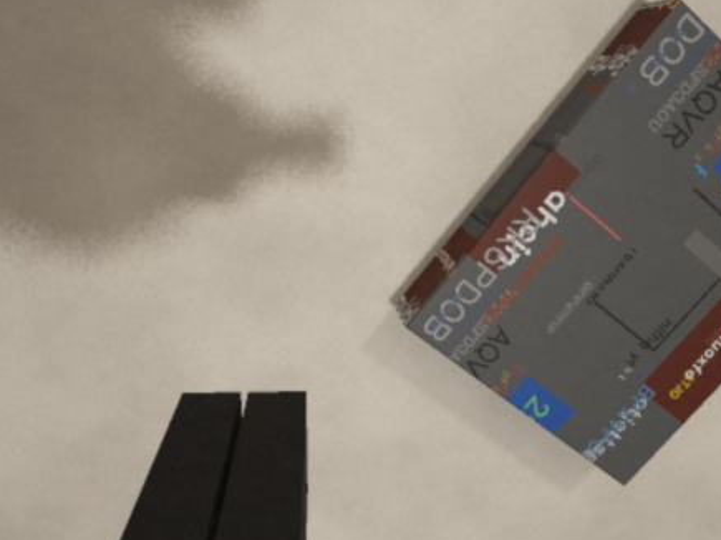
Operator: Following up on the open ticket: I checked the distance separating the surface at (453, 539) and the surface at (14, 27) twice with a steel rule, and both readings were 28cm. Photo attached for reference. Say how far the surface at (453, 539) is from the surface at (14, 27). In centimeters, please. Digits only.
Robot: 28
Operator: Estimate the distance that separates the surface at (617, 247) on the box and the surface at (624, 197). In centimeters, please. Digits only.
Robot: 1.9
